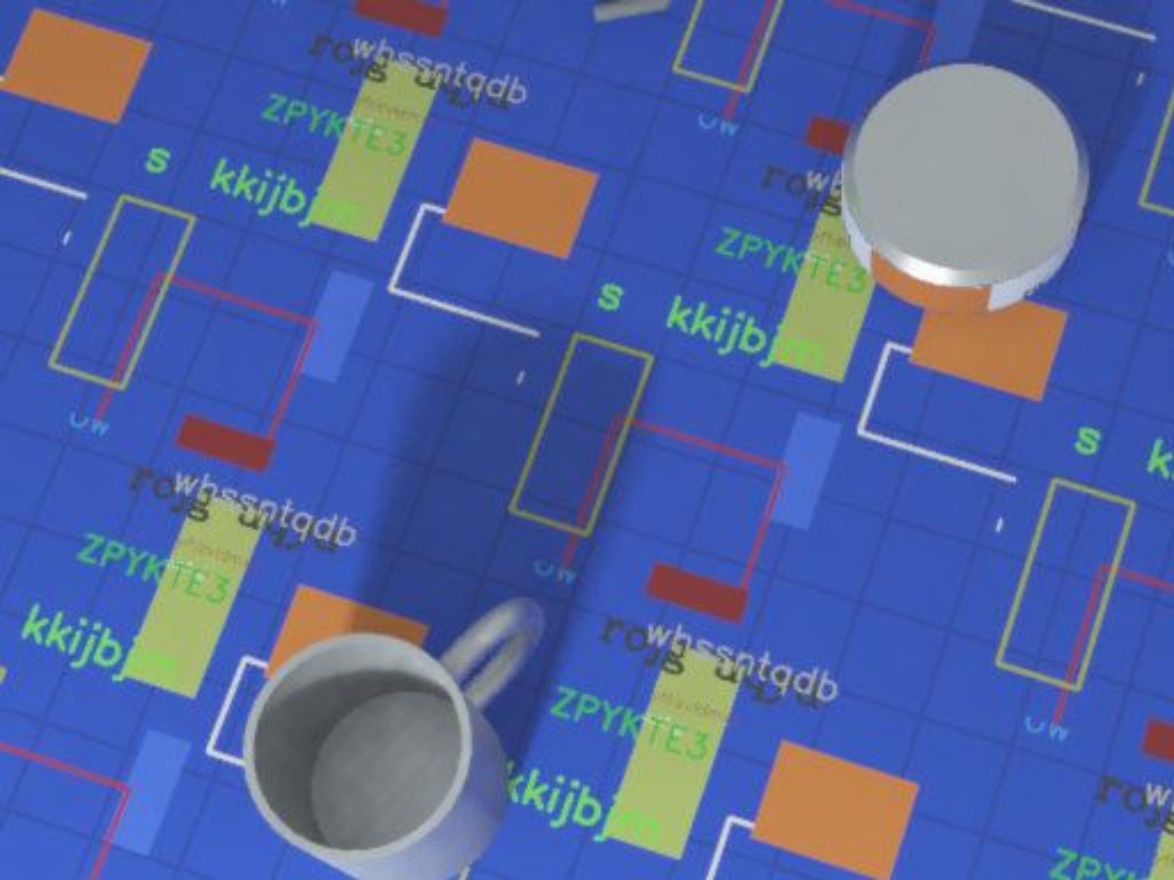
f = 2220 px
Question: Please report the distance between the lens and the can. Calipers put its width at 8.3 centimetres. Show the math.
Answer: True span = 8.3 cm (your figure)
Edges: (842, 186), (1085, 186)
Span in pixels = 1085 - 842 = 243 px
Distance = focal length * true span / span in pixels = 2220 * 8.3 / 243 = 75.8 cm
